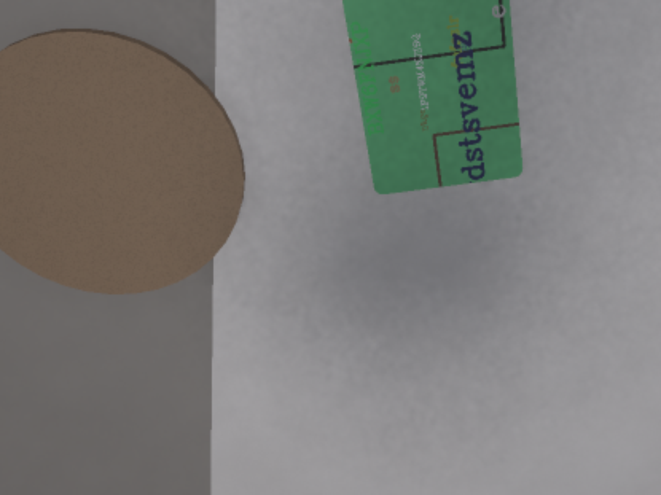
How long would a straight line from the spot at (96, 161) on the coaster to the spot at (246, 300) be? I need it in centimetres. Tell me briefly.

Straight line: 7.7cm.

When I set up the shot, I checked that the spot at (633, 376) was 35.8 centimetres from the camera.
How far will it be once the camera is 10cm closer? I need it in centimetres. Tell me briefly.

Going by the figure you gave, it's 25.8cm.

